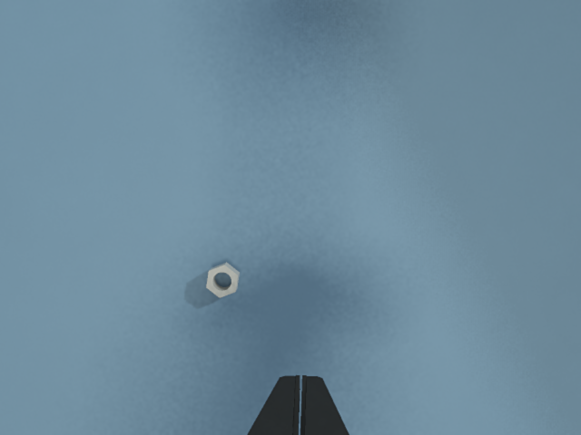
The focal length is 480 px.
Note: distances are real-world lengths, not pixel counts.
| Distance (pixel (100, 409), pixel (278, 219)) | 11.9 cm |
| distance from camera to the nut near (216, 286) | 21.1 cm |
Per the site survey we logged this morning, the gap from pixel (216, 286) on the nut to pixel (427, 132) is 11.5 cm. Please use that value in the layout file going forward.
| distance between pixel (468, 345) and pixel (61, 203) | 19.4 cm |
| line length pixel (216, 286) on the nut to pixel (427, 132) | 11.5 cm |
